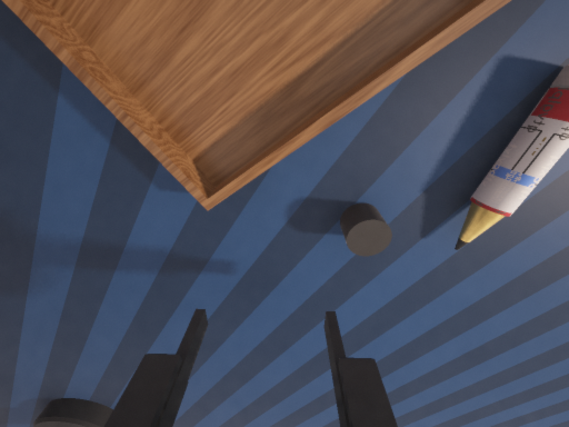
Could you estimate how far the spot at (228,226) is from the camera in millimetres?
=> 141
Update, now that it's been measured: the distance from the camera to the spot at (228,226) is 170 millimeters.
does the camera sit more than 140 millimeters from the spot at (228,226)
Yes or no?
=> Yes
